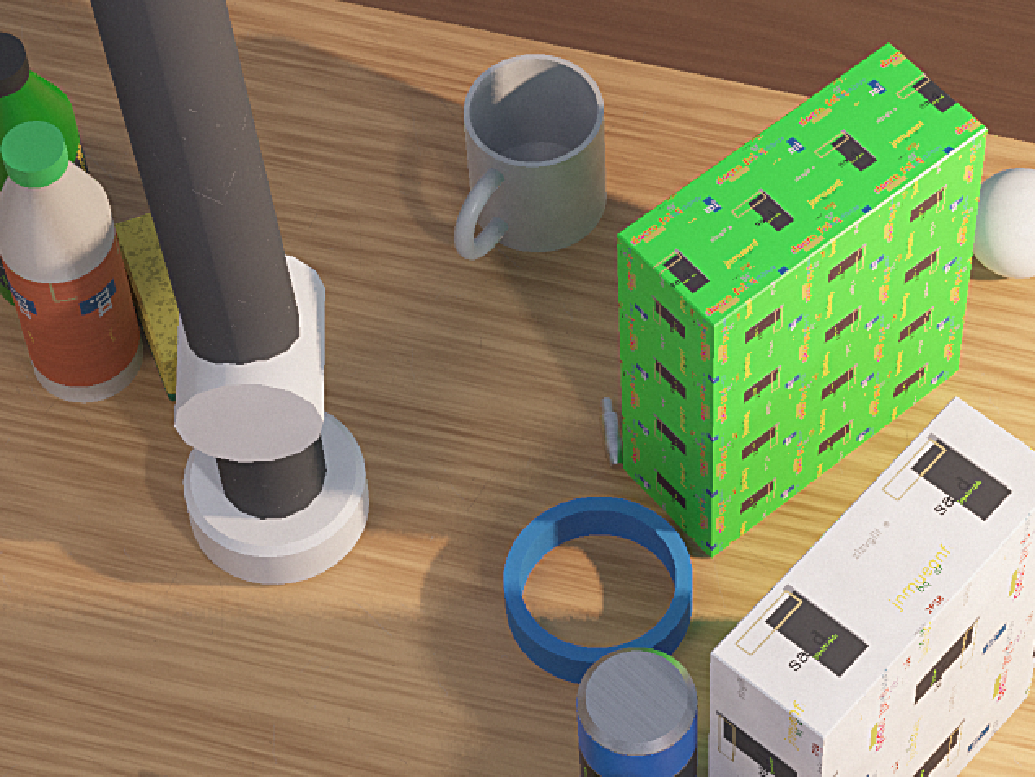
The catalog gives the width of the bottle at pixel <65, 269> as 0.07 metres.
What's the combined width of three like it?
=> Going by the figure you gave, it's 0.21 metres.
